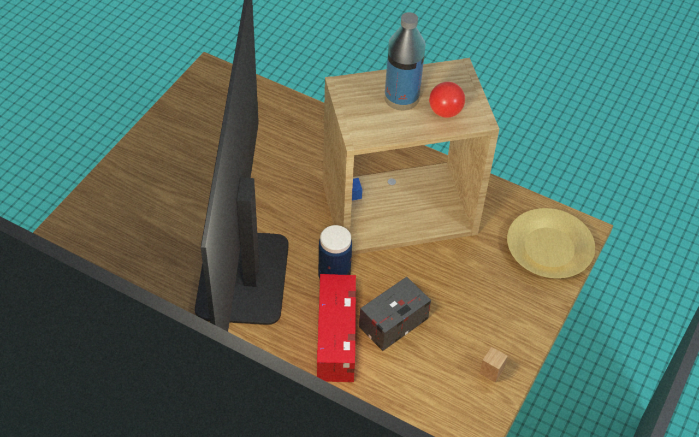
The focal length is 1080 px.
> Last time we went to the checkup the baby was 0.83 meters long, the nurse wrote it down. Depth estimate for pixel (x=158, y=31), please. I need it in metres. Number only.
3.59
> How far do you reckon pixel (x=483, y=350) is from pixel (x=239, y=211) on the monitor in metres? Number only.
0.55
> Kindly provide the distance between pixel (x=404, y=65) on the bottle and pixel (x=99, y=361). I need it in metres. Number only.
0.74
